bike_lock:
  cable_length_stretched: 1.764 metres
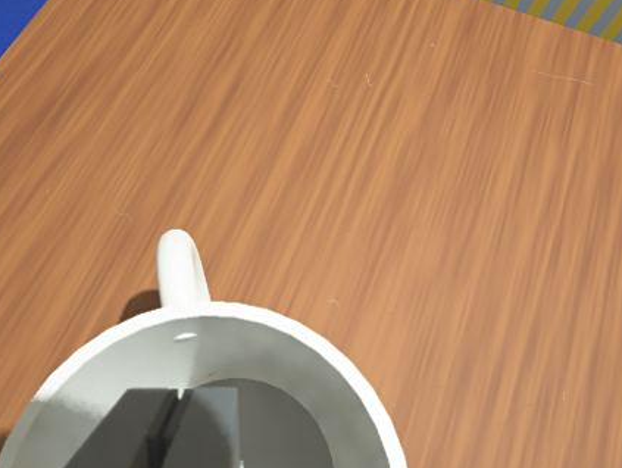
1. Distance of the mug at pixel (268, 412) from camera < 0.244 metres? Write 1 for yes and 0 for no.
1
